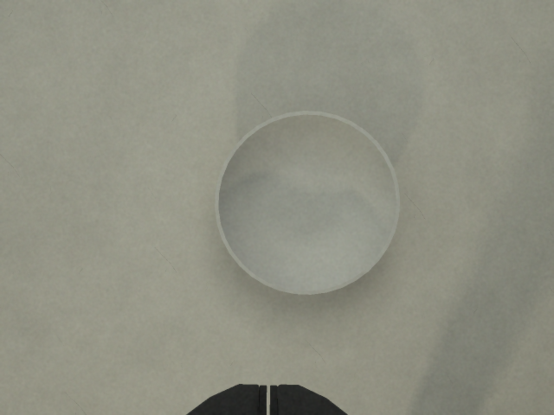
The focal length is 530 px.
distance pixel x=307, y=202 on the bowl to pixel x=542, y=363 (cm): 26.2
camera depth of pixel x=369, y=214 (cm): 44.7
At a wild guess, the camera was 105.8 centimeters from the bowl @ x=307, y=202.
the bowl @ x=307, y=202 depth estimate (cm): 45.7
